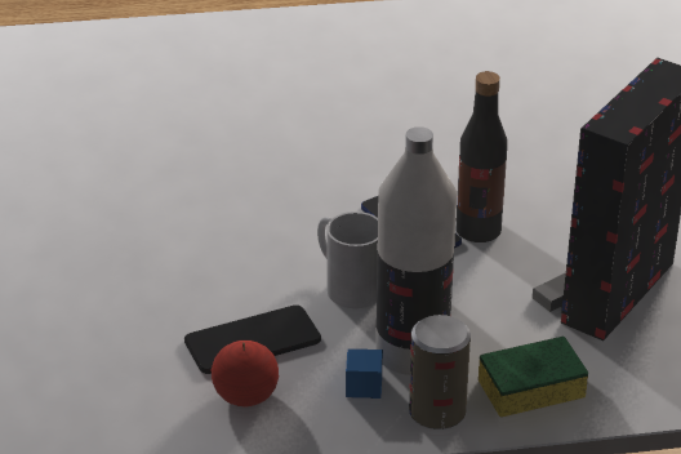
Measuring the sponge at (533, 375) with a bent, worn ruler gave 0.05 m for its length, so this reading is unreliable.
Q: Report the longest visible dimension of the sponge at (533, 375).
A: 0.12 m
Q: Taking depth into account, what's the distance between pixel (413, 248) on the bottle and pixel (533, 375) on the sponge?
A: 0.21 m
